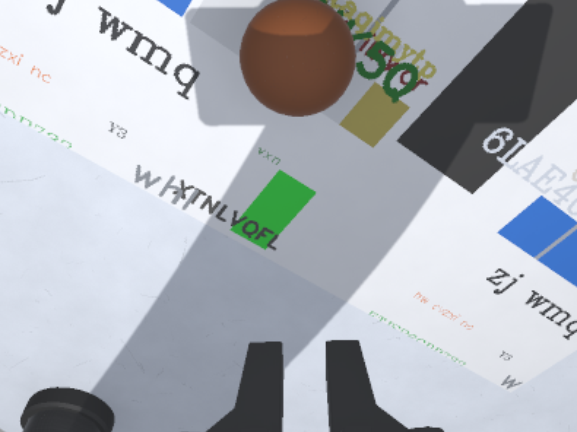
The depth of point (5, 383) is 55.6 cm.
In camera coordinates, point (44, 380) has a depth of 55.1 cm.
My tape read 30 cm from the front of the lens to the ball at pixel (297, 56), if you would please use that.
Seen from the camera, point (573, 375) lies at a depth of 55.4 cm.
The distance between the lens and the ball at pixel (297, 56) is 30 cm.
